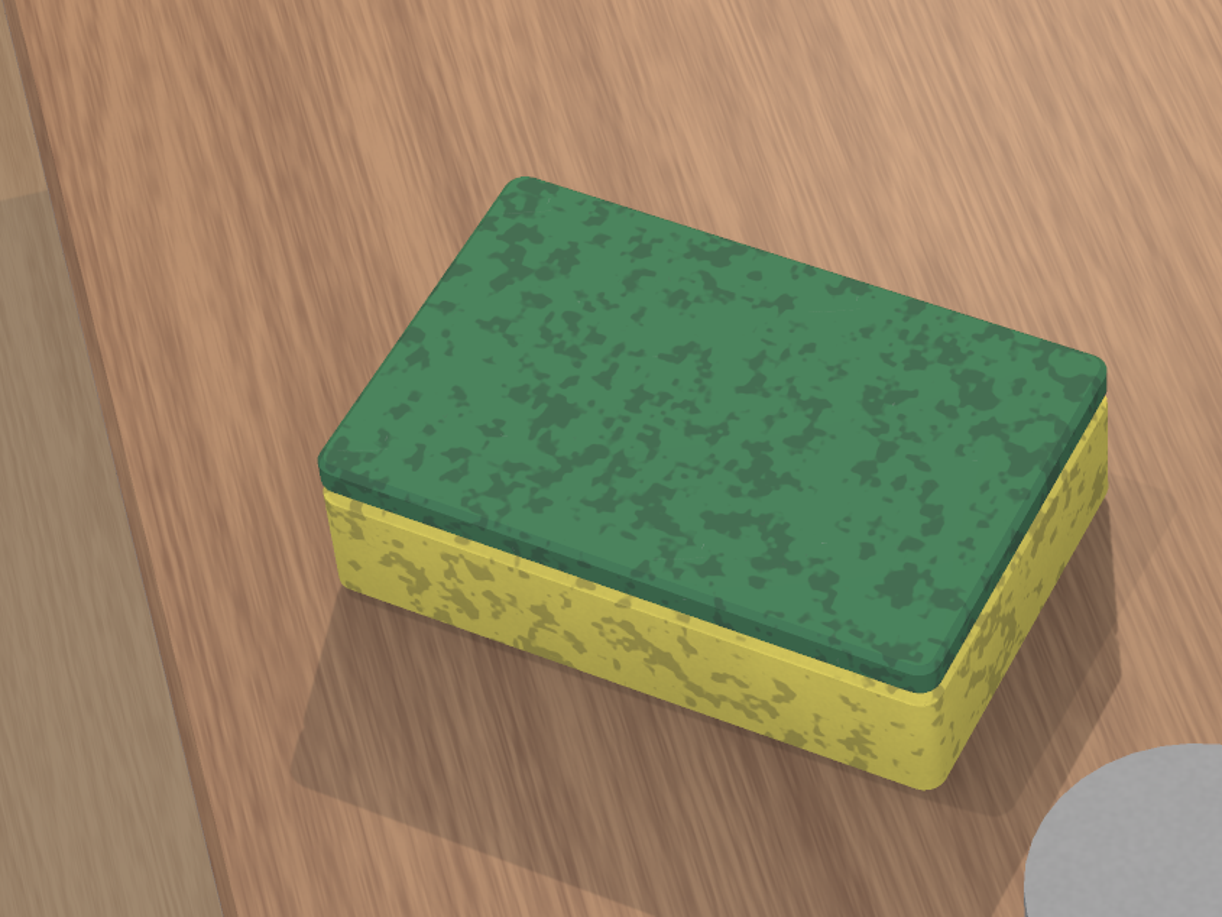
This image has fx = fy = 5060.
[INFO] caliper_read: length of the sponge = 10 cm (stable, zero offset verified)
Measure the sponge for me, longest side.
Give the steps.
Actual span ≈ 10.0 cm (given)
So the length is 10.0 cm.
